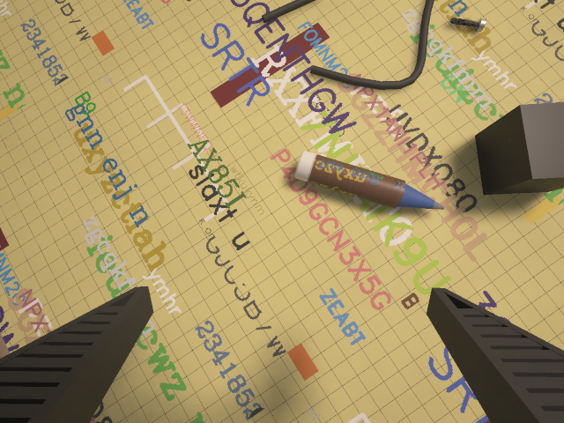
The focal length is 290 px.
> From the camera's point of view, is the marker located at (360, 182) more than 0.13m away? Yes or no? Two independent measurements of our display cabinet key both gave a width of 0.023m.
yes
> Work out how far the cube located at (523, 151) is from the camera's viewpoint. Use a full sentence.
Relative to the camera, the cube located at (523, 151) sits at a depth of 0.157m.
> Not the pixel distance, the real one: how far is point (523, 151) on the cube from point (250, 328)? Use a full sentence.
Going straight from point (523, 151) on the cube to point (250, 328) covers 0.187m.
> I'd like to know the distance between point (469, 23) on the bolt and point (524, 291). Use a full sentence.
The vector from point (469, 23) on the bolt to point (524, 291) has a length of 0.184m.
